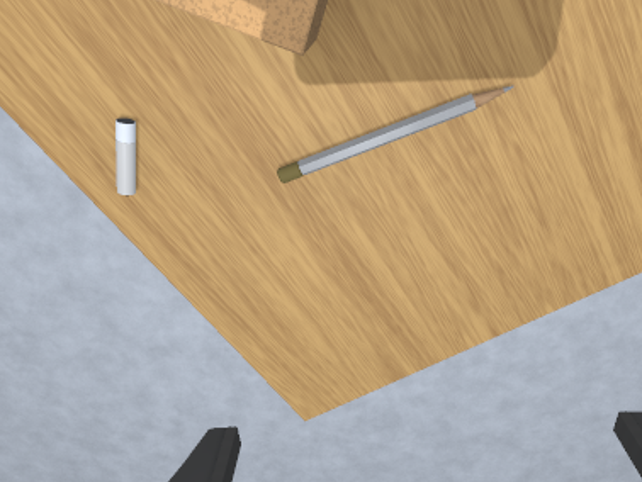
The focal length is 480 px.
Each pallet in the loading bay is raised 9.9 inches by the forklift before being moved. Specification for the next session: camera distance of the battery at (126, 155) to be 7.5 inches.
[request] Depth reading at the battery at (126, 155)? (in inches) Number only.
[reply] 11.2
